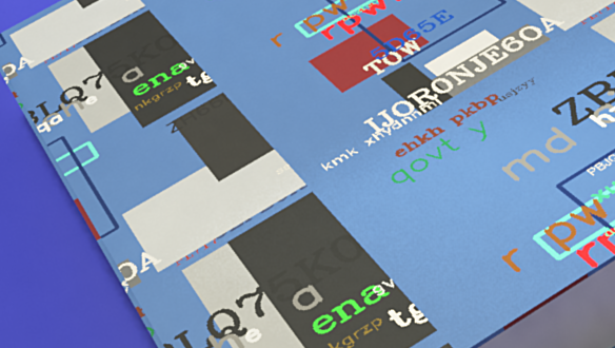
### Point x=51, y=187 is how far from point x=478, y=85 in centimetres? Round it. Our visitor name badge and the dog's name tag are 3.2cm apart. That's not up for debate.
12

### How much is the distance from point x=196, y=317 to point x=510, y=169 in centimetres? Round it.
6

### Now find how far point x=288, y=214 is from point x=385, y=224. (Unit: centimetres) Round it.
2

